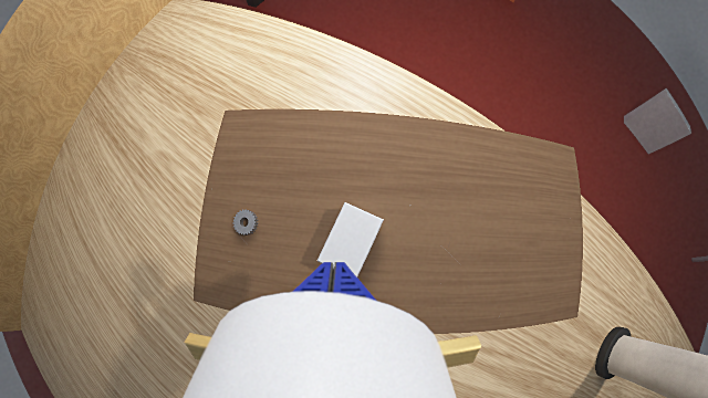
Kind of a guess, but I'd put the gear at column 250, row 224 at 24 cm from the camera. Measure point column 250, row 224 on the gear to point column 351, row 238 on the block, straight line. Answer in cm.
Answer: 11.4
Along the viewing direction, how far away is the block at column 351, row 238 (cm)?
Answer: 23.7
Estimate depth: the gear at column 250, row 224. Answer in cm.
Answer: 26.5
